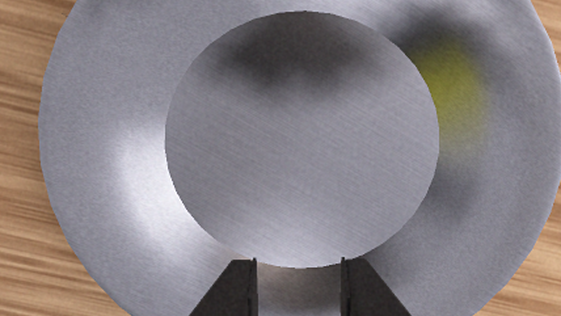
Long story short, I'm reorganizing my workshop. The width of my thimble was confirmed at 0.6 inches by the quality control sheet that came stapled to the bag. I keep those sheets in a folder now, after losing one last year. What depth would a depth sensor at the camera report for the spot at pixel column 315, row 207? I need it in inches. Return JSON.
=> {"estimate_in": 8.8}
